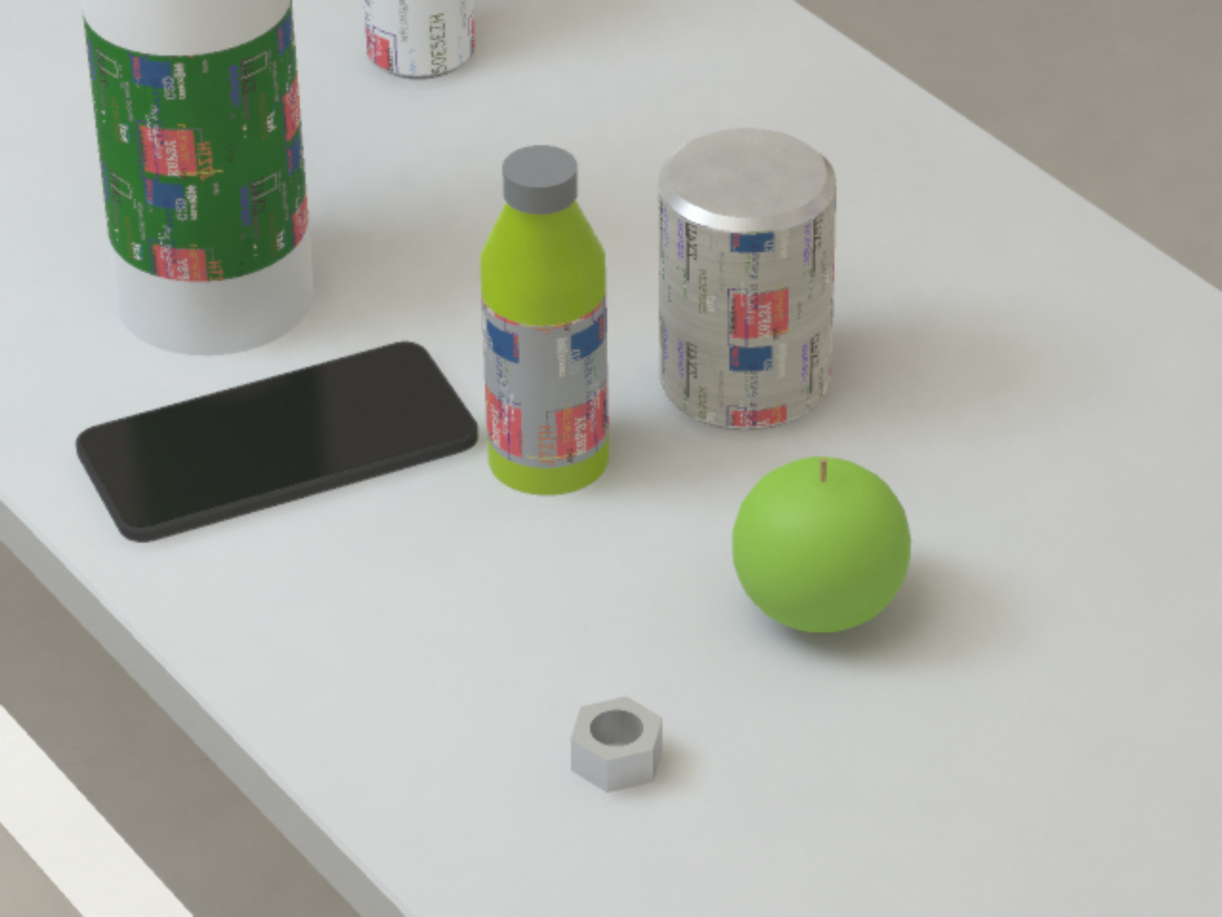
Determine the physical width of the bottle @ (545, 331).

Something like 0.05 meters.

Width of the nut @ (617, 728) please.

Probably around 0.03 meters.

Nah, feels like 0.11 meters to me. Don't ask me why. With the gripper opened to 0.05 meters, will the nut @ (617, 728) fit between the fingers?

yep

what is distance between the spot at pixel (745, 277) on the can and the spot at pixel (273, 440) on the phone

Approximately 0.21 meters.

